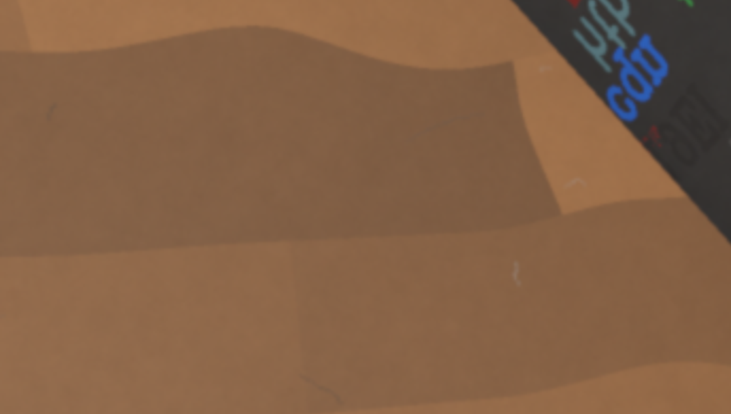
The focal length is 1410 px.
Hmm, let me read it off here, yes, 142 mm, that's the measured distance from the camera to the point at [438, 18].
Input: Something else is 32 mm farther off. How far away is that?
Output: 174 mm
